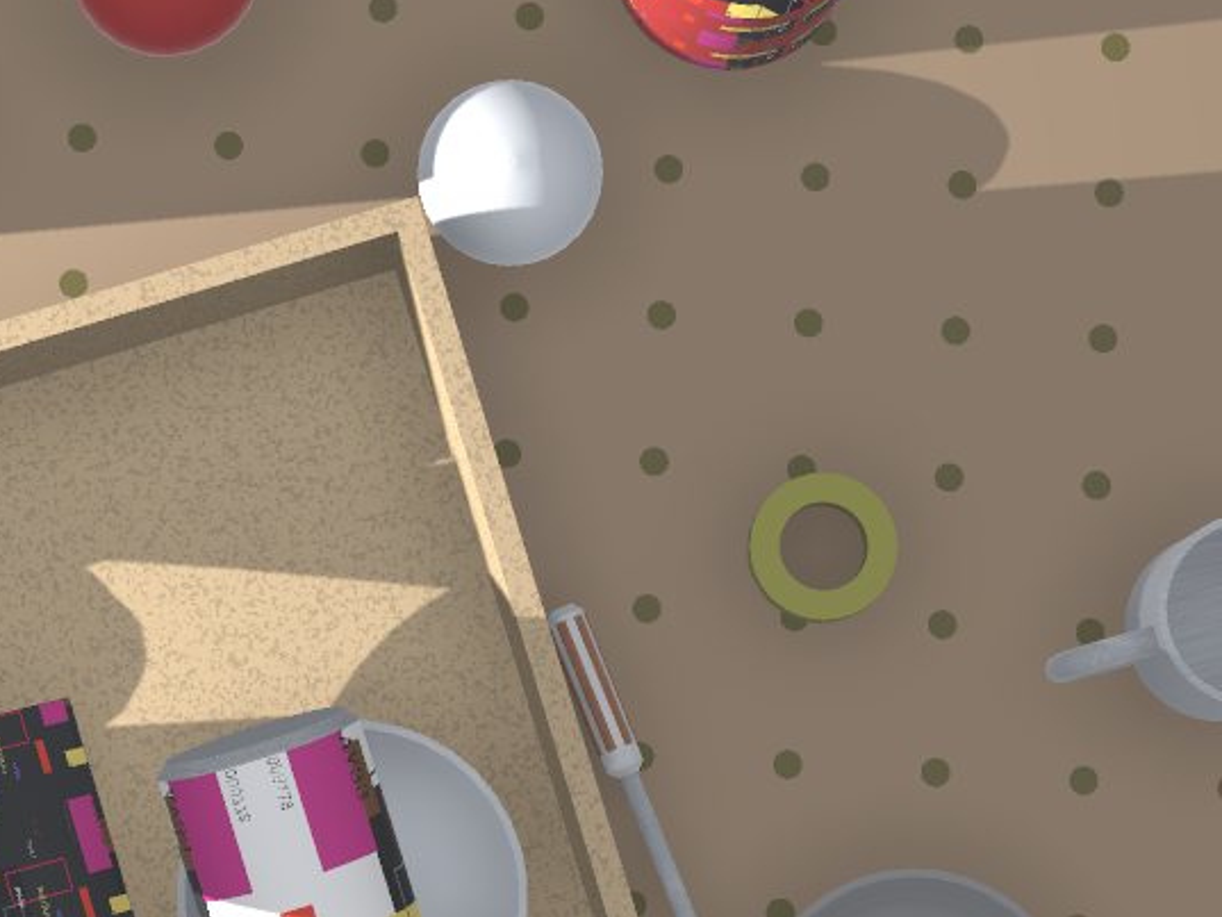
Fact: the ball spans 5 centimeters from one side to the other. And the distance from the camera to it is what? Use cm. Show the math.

Real size = 5.0 cm (as stated)
Edges: (444, 237), (575, 107)
Size in pixels = √((575 - 444)² + (237 - 107)²) = 185 px
Focal length ≈ 6840 px
Depth = focal length × real size / size in pixels = 6840 × 5.0 / 185 = 184.9 cm
